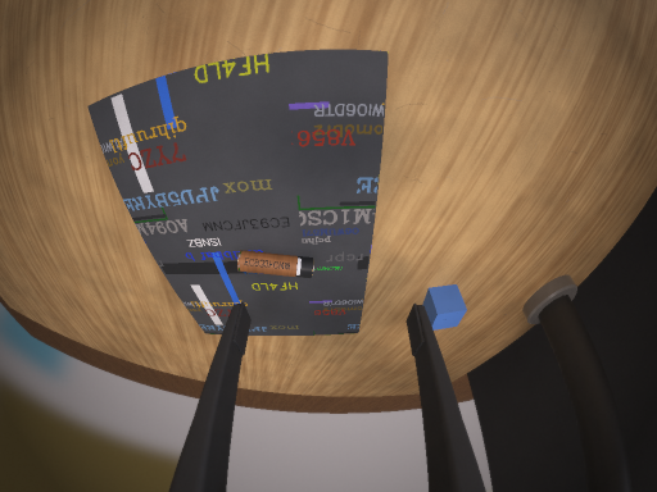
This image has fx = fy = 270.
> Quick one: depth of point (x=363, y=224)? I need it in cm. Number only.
16.5
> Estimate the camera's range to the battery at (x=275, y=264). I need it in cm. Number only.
16.9
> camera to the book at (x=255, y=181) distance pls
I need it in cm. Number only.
14
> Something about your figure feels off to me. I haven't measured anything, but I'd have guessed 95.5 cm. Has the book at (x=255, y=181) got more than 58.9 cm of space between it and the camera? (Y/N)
N.
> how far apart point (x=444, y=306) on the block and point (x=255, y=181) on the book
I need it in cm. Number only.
19.1
